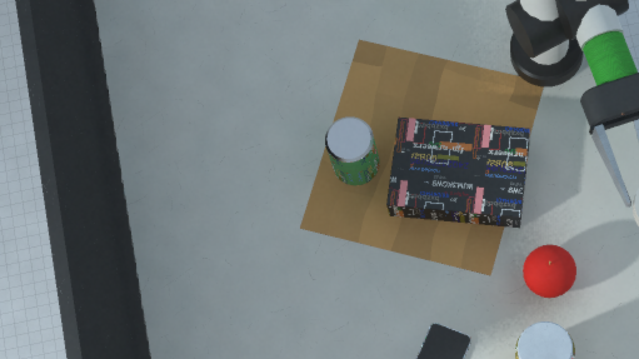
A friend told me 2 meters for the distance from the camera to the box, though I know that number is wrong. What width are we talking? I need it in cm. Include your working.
Distance ≈ 254.0 cm
Edges: (391, 165), (524, 178)
Apparent size = √((524 − 391)² + (178 − 165)²) = 134 px
Focal length ≈ 1660 px
True size = distance × apparent size / focal length = 254.0 × 134 / 1660 = 20.5 cm
